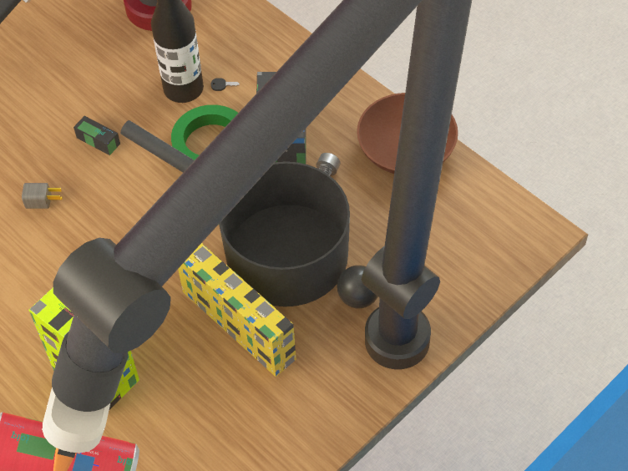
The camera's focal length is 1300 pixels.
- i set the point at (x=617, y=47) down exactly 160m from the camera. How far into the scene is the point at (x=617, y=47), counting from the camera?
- Roughly 2.99m. The 160m figure must have the wrong number or unit.
